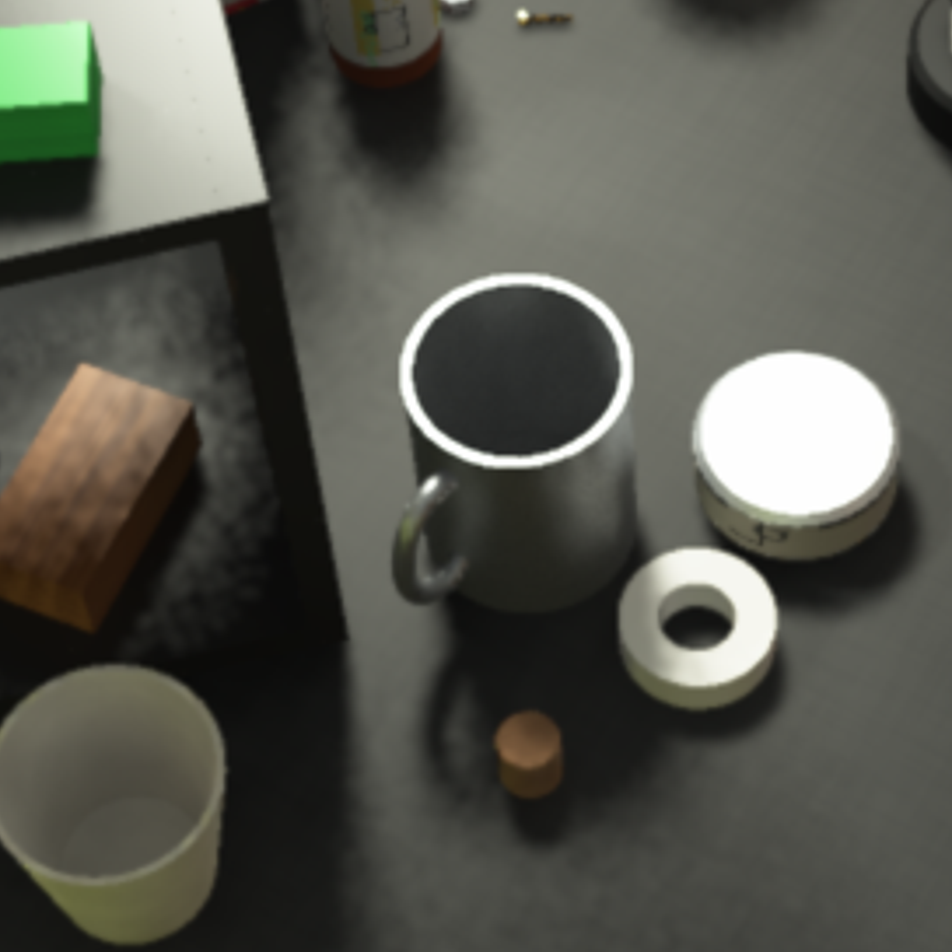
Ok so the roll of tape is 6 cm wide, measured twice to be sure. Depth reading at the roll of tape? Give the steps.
Real size ≈ 6.0 cm, as given
Endpoints: (621, 628), (775, 628)
Apparent size = 775 - 621 = 154 px
Focal length ≈ 3270 px
Distance from the camera = focal length × real size / apparent size = 3270 × 6.0 / 154 = 127.4 cm
